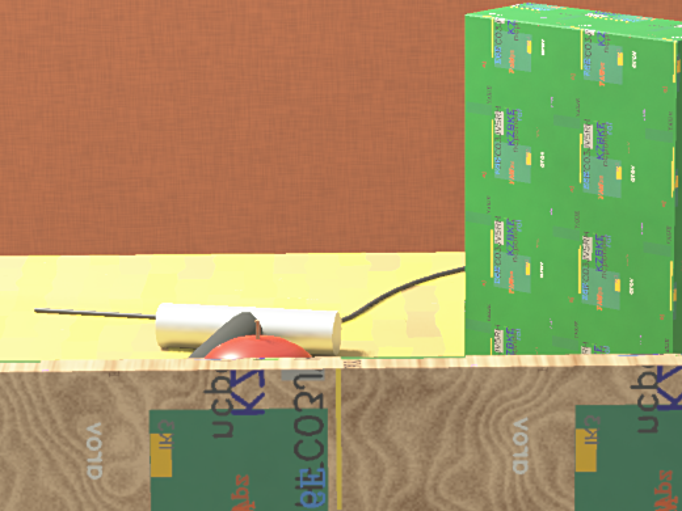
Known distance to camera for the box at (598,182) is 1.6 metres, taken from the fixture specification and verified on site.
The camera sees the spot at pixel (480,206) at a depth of 1.65 metres.
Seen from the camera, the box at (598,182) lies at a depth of 1.6 metres.
